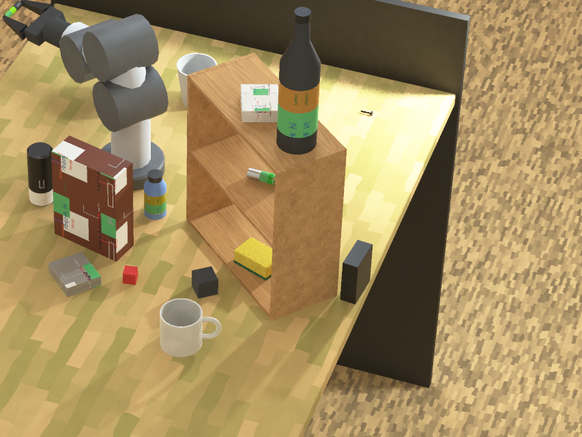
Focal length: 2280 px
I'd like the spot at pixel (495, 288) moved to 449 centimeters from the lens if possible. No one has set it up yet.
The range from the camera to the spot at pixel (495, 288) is 594 centimeters.
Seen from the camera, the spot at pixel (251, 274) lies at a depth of 457 centimeters.
